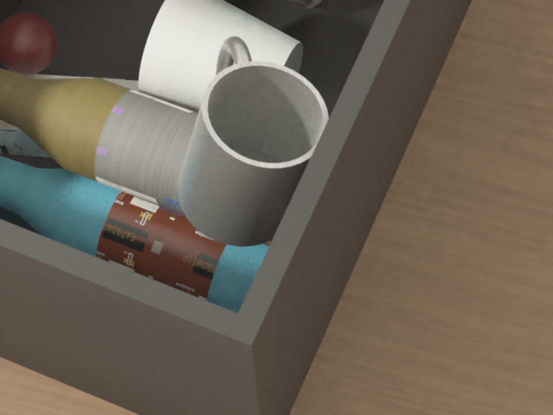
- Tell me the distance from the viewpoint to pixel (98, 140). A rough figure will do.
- It's about 36 inches away.
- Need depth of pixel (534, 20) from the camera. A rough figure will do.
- Estimated at 42 inches.
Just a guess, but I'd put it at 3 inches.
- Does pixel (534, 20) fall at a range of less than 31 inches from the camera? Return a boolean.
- False
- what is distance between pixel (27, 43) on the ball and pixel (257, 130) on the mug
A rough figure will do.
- roughly 8 inches
